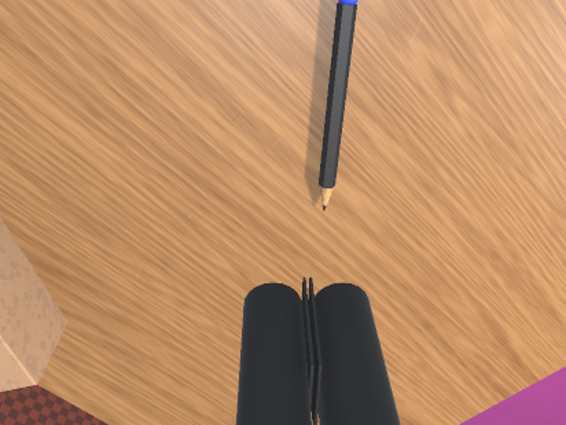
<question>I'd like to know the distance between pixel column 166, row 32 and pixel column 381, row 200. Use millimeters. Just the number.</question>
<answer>109</answer>
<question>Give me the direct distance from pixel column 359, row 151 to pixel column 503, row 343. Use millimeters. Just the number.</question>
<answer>137</answer>
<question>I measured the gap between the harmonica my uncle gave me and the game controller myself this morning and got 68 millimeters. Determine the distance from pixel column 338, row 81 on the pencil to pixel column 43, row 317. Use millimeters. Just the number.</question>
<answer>167</answer>
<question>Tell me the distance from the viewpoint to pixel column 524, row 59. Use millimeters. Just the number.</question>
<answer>193</answer>
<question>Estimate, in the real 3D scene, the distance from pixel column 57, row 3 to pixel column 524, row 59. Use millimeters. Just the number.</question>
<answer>170</answer>
